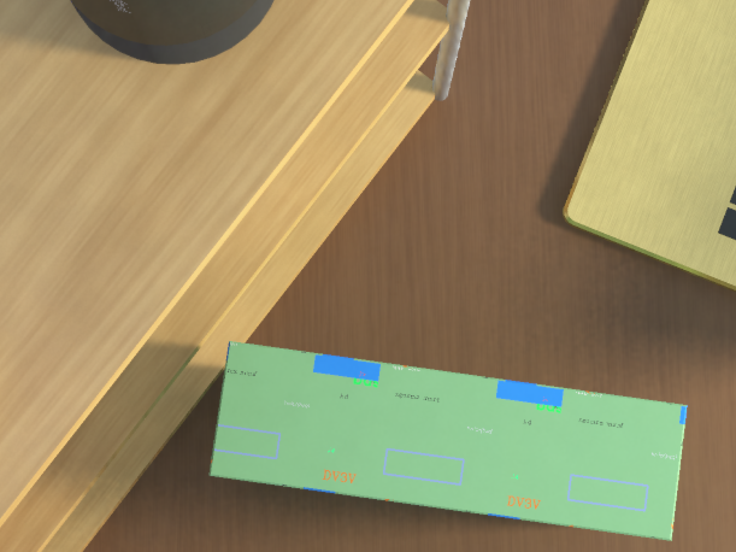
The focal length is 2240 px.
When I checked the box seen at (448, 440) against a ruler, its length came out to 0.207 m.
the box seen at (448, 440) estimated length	0.207 m.
